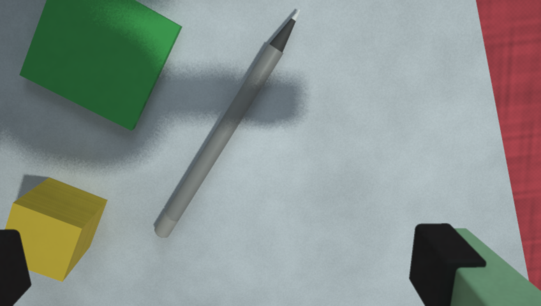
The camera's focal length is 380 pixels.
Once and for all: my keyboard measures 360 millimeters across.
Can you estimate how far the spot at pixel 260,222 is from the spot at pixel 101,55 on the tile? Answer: approximately 111 millimeters
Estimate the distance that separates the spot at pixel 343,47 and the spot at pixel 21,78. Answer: approximately 150 millimeters
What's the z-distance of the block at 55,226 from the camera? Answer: approximately 167 millimeters
